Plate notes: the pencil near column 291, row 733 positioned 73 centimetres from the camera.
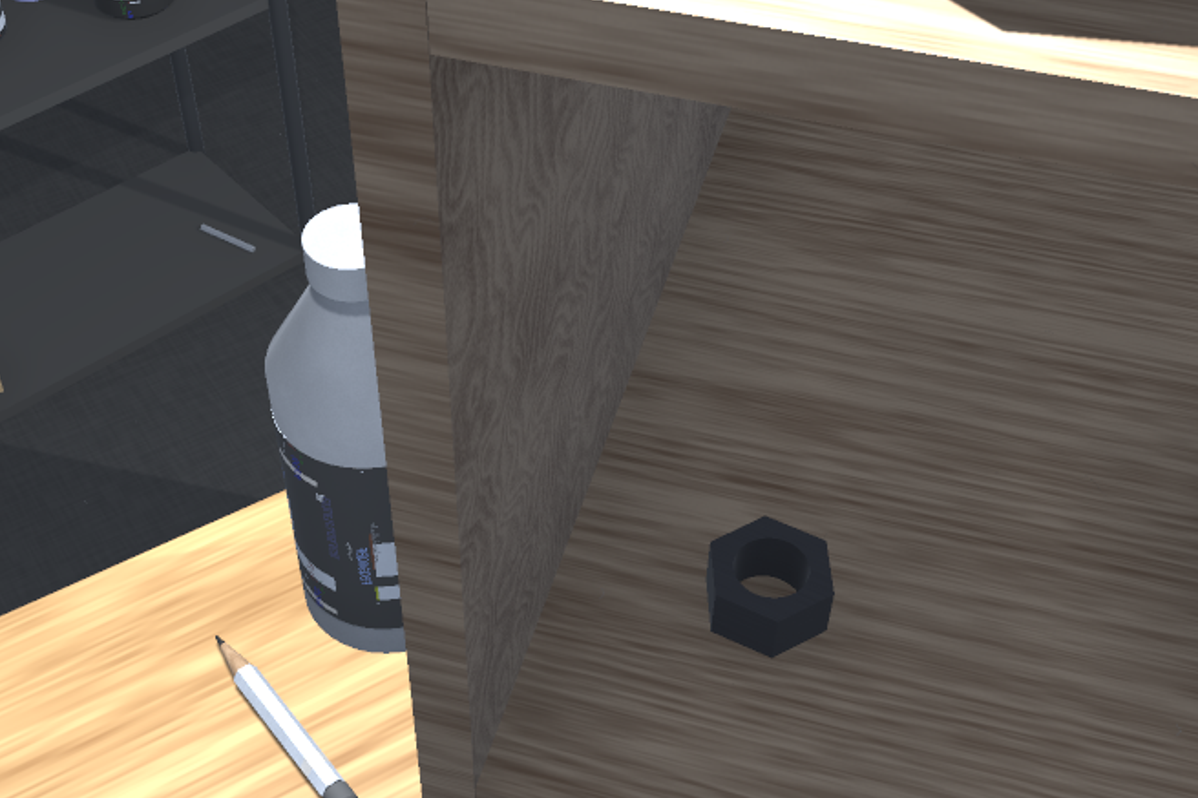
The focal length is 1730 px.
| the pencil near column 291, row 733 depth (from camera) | 73 centimetres |
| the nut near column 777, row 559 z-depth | 47.3 centimetres |
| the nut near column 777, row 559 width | 3.3 centimetres |
